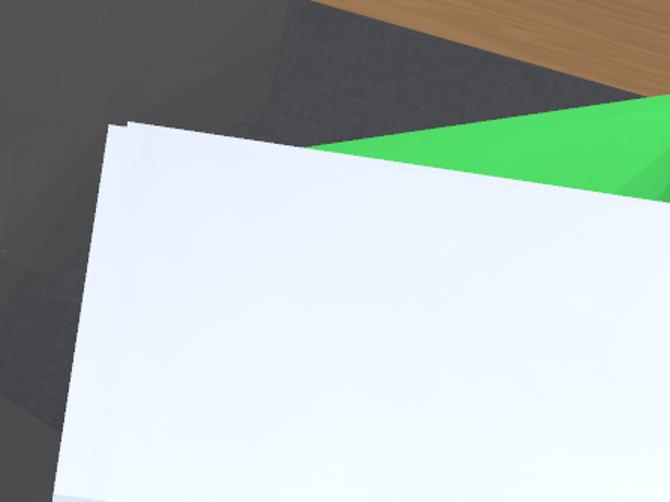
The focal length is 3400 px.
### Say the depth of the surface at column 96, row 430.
Roughly 1.052 m

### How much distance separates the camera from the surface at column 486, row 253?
Roughly 1.137 m

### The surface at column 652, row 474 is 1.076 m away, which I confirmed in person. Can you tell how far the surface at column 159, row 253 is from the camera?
Roughly 1.113 m

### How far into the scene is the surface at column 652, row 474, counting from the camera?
1.076 m

